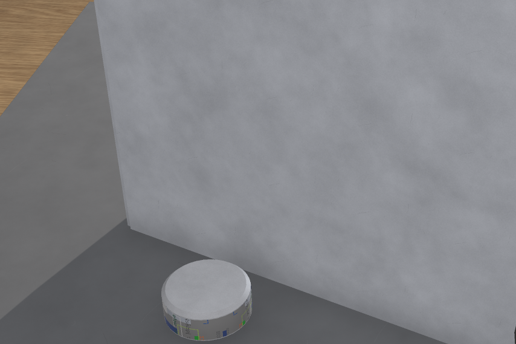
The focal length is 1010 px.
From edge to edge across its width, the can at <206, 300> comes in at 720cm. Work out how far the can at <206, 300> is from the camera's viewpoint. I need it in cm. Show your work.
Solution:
720cm can't be right, so I'll go by the picture.
True span ≈ 8.2 cm
Edges: (162, 305), (250, 294)
Span in pixels = sqrt((250 - 162)^2 + (305 - 294)^2) = 89 px
Distance from the camera = focal length * true span / span in pixels = 1010 * 8.2 / 89 = 93.1 cm
